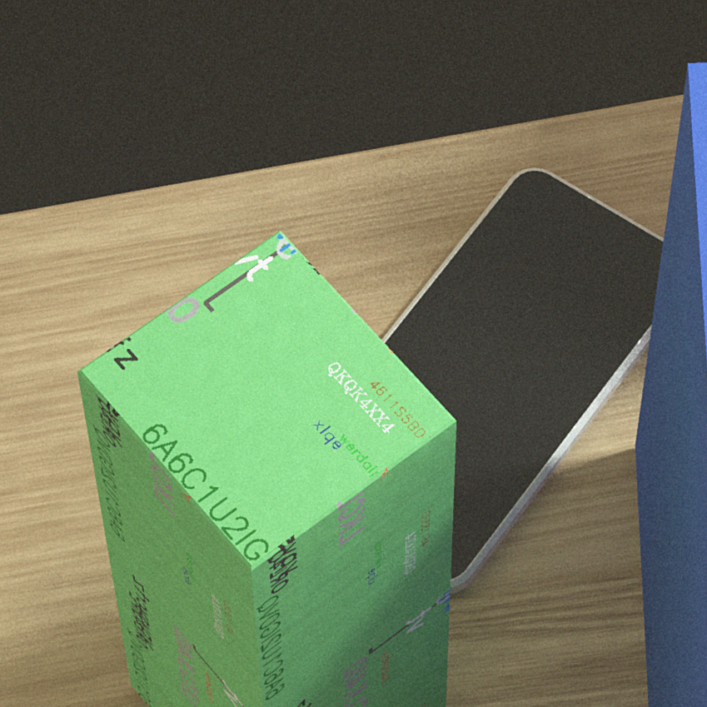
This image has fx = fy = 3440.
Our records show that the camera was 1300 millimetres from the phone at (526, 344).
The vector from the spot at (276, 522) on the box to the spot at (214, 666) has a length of 122 millimetres.
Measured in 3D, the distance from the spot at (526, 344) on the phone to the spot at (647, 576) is 113 millimetres.
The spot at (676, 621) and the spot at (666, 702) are 52 millimetres apart.
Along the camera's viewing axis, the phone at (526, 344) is 1300 millimetres out.
